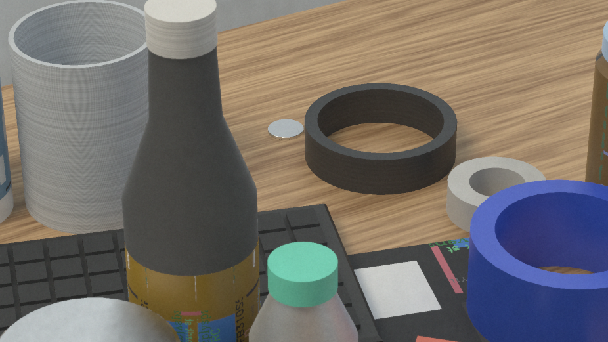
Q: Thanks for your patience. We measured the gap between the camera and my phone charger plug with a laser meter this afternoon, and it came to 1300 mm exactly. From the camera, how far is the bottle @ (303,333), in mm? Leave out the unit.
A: 760
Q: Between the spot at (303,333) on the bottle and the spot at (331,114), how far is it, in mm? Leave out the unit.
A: 355
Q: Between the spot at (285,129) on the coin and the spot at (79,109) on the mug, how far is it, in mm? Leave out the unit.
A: 176
